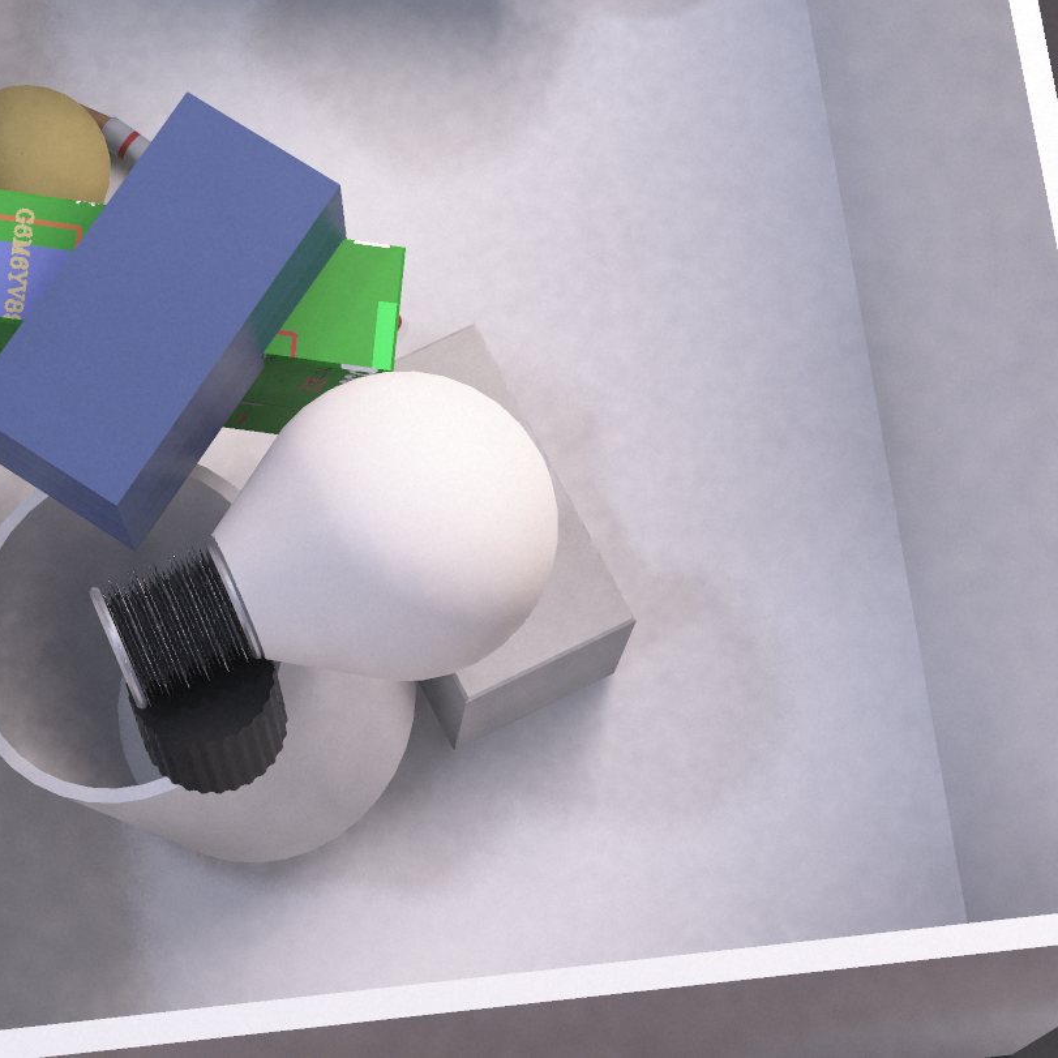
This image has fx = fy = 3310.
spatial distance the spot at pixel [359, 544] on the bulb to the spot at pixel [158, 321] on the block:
63 mm
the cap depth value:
635 mm
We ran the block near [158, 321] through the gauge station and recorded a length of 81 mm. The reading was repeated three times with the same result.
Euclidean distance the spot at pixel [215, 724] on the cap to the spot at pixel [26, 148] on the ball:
188 mm
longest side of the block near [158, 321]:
81 mm
